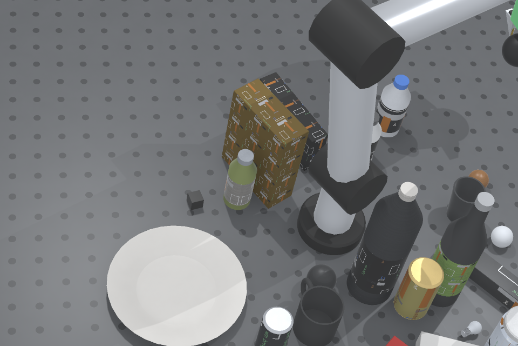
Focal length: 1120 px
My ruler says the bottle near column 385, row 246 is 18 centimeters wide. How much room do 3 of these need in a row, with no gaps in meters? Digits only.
0.54
